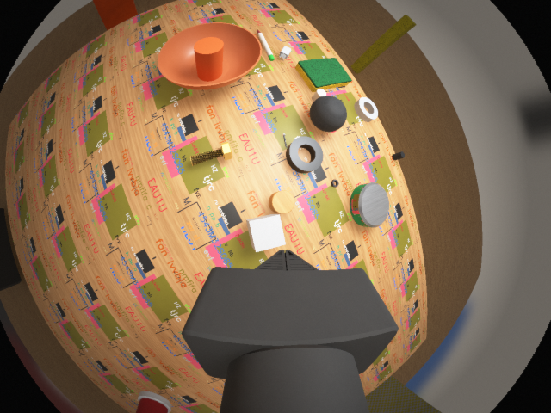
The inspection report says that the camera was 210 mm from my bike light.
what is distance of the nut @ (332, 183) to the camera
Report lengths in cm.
~31.7 cm.

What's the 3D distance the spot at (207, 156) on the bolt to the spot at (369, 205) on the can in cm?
~28.3 cm.

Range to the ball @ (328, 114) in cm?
~26.1 cm.

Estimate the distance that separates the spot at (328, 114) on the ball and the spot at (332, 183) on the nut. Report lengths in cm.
~12.1 cm.

